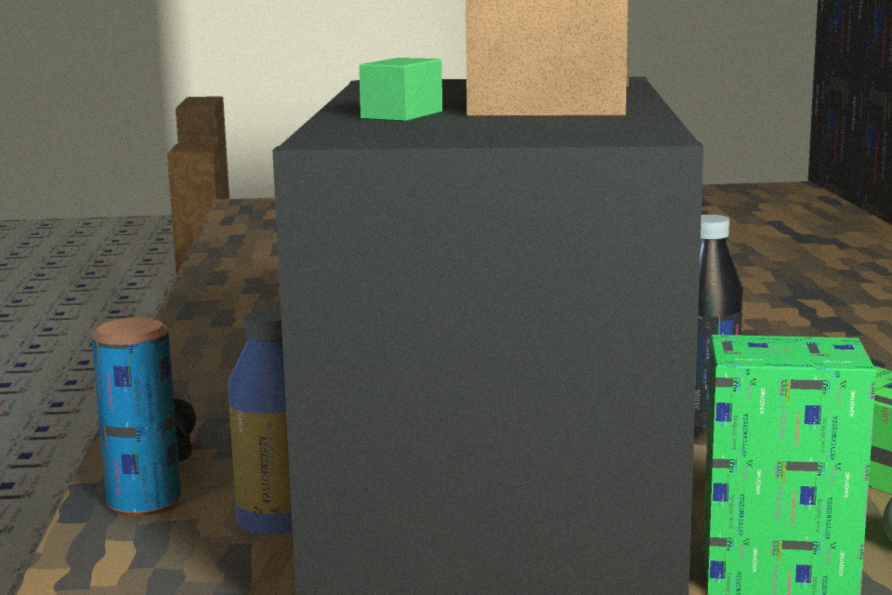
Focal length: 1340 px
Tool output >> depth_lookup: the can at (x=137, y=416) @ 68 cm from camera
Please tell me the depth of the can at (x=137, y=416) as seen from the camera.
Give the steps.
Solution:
Depth = 68.0 cm (from the question)
No estimate is needed, so the answer is 68.0 cm.
